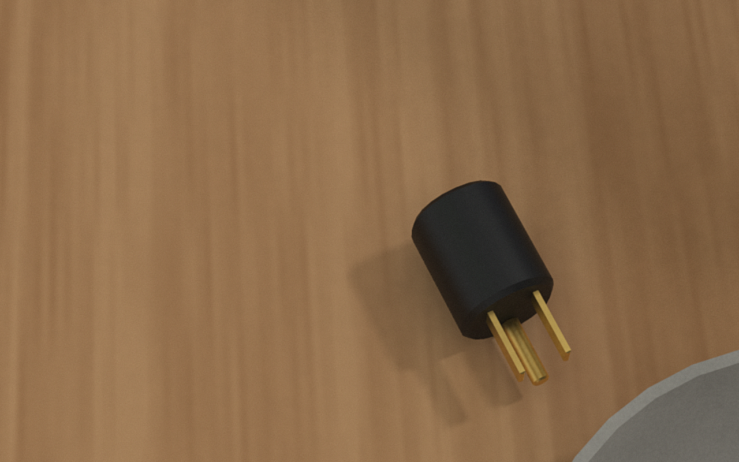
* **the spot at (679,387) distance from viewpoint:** 16 inches
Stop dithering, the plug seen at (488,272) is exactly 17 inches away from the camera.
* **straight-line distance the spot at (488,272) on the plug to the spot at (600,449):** 2 inches
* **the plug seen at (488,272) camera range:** 17 inches
